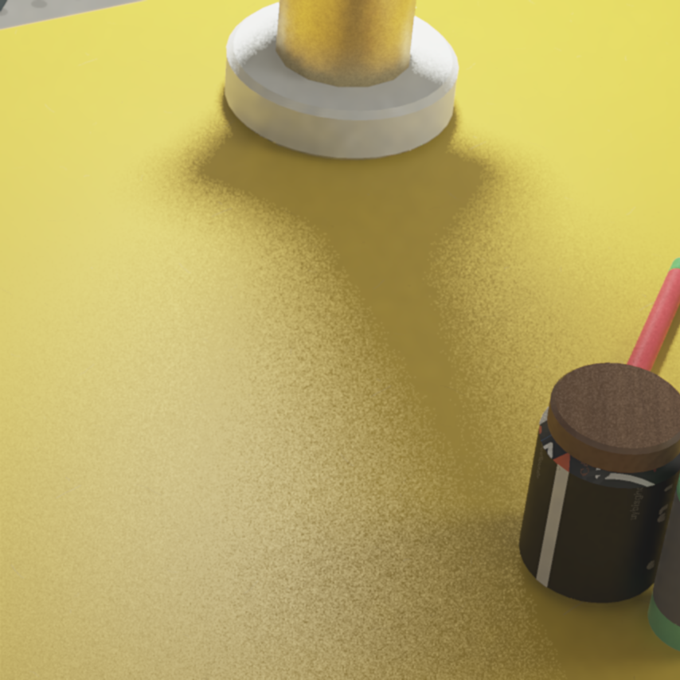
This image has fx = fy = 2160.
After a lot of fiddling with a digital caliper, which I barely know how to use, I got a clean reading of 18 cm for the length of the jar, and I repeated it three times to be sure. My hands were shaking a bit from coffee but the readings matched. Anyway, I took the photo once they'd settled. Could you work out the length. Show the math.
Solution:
Physical size ≈ 18.0 cm (as stated)
Answer: 18.0 cm
